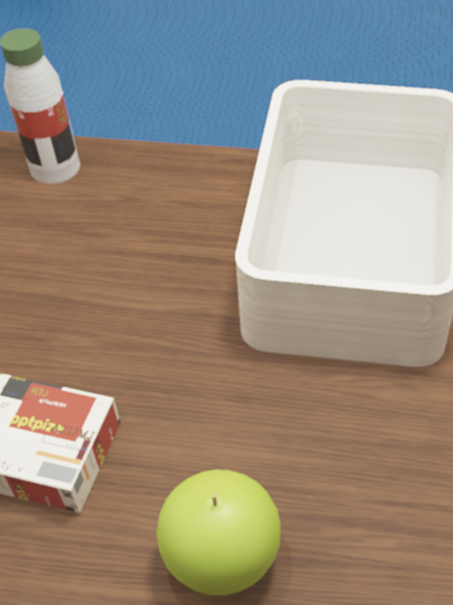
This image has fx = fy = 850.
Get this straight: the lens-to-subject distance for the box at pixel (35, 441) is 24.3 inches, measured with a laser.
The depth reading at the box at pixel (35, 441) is 24.3 inches.
